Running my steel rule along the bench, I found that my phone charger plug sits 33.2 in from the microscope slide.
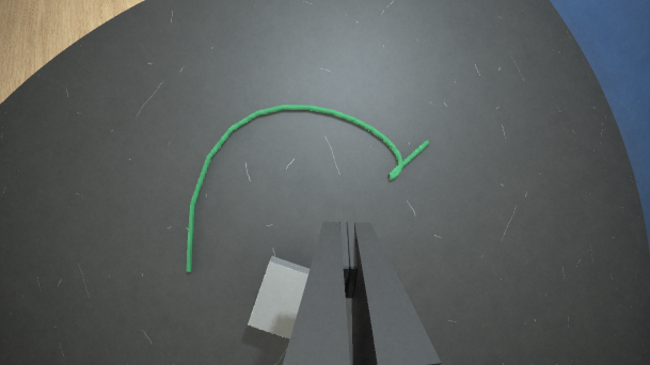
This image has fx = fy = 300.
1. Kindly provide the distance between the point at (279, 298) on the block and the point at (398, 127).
About 5.5 in apart.
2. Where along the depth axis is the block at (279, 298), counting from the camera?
Estimated at 6 in.
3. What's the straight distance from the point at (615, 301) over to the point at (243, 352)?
Roughly 16.4 in.
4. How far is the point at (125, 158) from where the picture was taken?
Estimated at 7 in.
